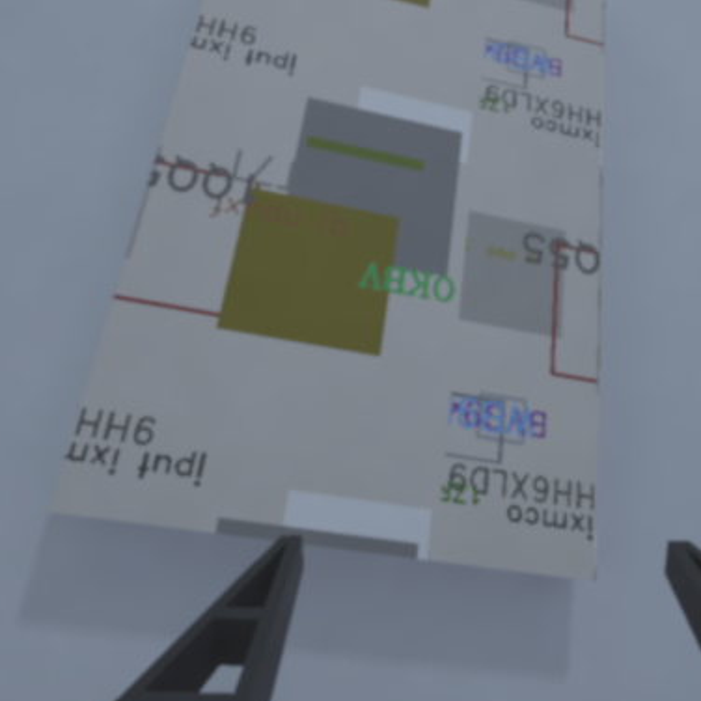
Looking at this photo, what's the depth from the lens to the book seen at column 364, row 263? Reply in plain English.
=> Roughly 22 centimeters.
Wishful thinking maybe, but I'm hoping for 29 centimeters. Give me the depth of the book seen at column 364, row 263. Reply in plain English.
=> That's 22 centimeters.
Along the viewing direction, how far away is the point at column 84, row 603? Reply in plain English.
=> The camera is 20 centimeters from the point at column 84, row 603.
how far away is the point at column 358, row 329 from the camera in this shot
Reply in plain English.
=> Looks like 21 centimeters.
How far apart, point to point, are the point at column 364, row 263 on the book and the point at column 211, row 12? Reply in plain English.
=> Roughly 11 centimeters in a straight line.
